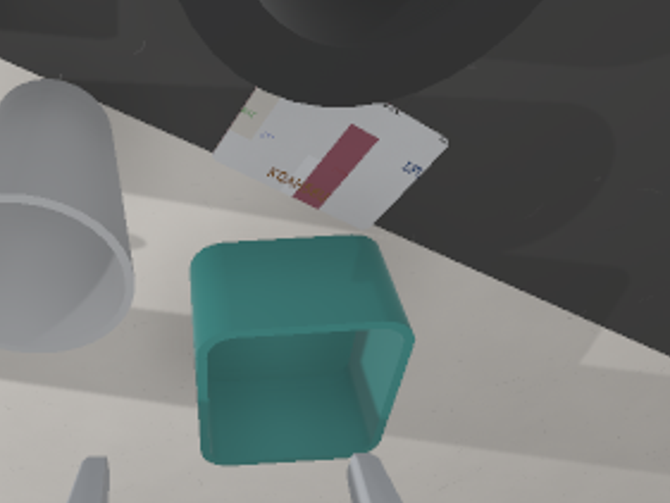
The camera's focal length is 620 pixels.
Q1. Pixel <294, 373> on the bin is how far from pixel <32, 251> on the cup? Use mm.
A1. 189

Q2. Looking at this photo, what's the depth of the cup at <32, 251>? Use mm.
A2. 216

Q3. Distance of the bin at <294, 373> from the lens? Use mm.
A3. 366

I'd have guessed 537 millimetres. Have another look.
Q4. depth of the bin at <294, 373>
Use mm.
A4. 366

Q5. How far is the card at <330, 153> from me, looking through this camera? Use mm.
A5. 273

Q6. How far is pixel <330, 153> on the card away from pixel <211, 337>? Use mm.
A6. 92

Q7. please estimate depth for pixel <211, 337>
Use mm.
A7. 251

